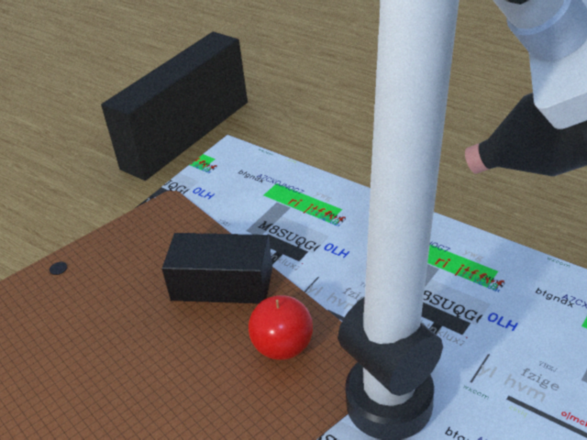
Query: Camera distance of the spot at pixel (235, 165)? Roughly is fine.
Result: 108 cm.
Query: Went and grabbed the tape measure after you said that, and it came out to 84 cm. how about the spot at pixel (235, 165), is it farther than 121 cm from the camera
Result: No.
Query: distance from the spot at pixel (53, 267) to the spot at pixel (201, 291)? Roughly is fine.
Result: 16 cm.
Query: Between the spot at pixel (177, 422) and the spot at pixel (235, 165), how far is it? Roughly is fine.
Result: 33 cm.
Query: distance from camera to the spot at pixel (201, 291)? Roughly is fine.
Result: 68 cm.
